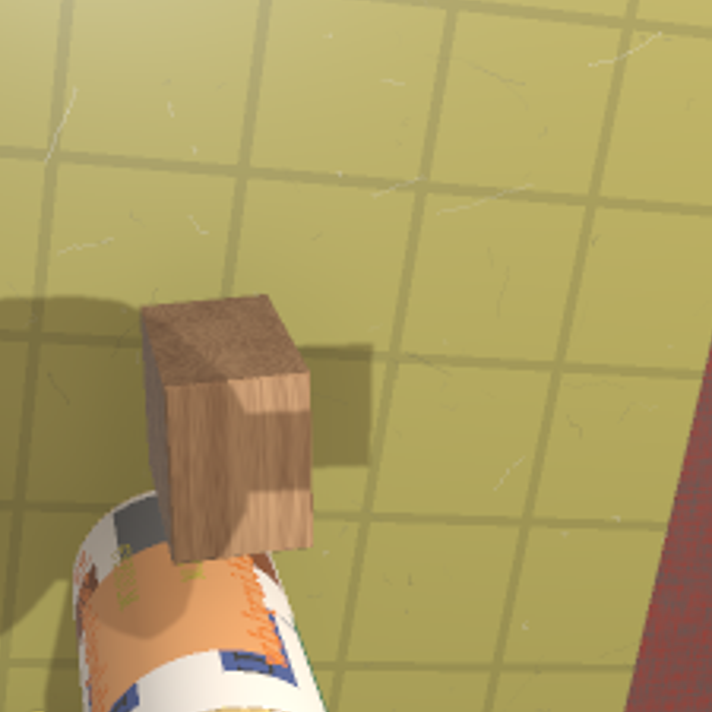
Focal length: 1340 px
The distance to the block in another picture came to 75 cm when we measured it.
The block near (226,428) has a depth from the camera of 37 cm.
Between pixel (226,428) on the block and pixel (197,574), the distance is 5 cm.
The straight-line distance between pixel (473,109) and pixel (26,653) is 23.2 cm.
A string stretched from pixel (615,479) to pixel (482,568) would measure 5.6 cm.
